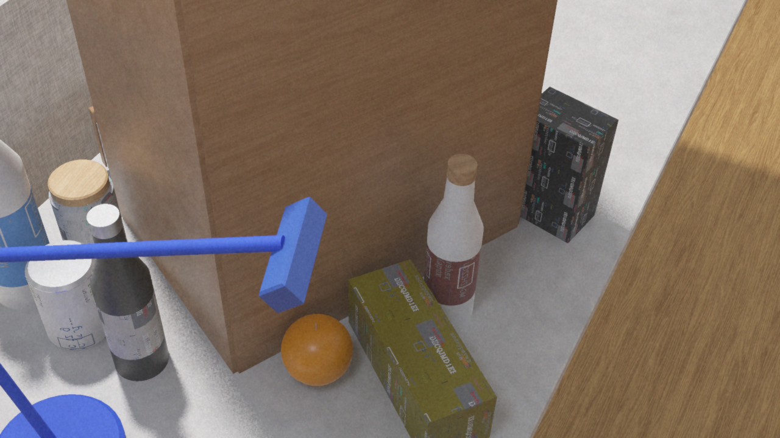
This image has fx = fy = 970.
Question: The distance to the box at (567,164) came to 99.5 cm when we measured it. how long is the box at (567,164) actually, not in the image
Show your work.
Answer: Distance from the camera: about 99.5 cm (from the question)
Edges: (548, 232), (581, 101)
Span in pixels = sqrt((581 - 548)^2 + (232 - 101)^2) = 135 px
True span = distance from the camera * span in pixels / focal length = 99.5 * 135 / 970 = 13.8 cm
